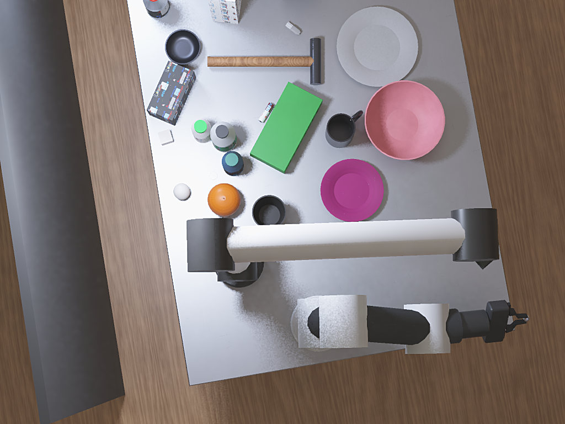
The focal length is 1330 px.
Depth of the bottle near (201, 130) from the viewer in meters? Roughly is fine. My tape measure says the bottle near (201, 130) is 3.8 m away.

3.8 m

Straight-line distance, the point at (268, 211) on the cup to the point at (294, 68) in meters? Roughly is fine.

~0.4 m

